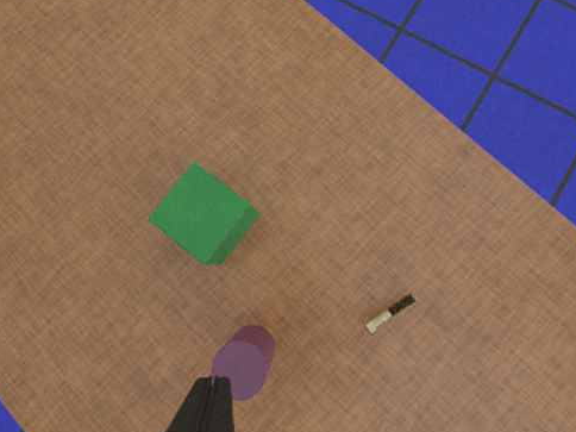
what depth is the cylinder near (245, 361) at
About 140 millimeters.
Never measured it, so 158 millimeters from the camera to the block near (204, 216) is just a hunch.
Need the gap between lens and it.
About 152 millimeters.
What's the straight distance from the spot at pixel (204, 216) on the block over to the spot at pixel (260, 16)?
About 128 millimeters.
